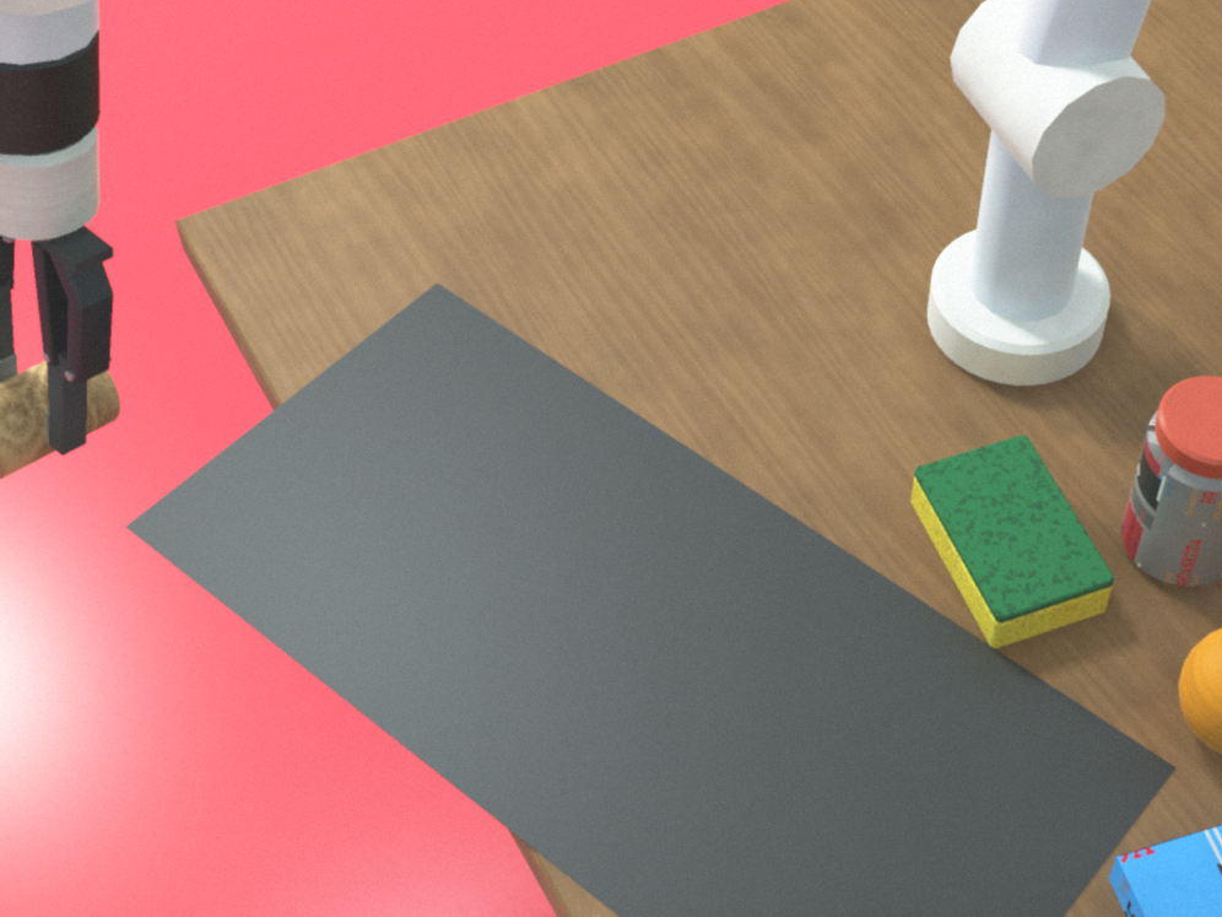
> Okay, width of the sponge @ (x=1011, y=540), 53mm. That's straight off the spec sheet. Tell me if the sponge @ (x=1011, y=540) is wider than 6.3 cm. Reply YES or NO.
NO
